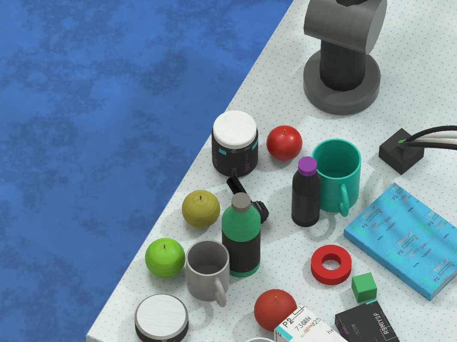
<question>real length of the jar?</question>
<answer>The longest visible dimension of the jar is 11 cm.</answer>
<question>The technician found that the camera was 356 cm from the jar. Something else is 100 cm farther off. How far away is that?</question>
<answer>That comes to 456 cm.</answer>
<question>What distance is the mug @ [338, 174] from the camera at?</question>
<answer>The camera sees the mug @ [338, 174] at a depth of 364 cm.</answer>
